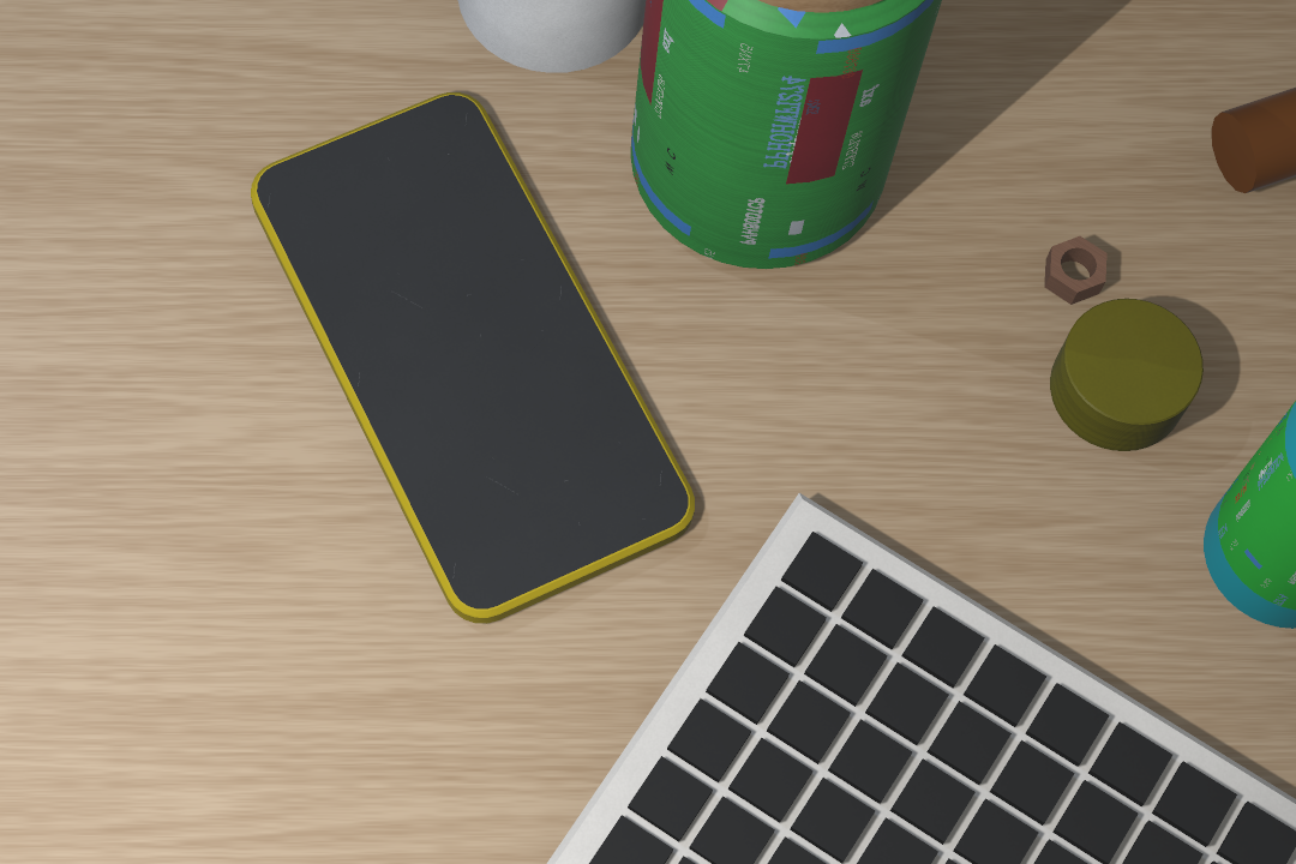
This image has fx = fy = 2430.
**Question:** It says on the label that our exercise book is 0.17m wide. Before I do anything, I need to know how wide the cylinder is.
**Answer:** about 0.038m

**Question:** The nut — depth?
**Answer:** about 0.709m

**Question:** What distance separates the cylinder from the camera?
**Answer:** about 0.677m

